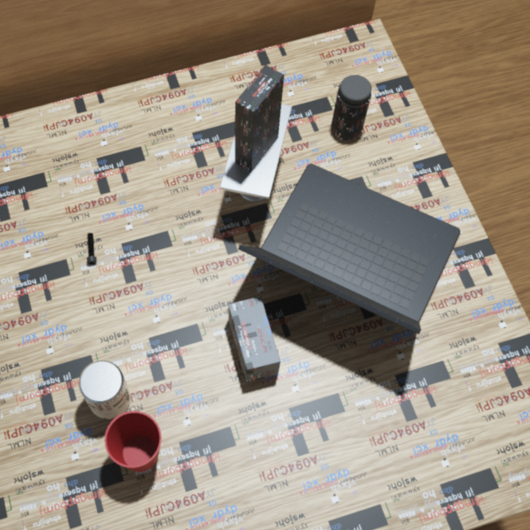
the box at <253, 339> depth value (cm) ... 139
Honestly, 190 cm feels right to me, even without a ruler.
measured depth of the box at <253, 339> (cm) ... 139
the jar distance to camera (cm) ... 153
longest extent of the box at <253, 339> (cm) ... 14
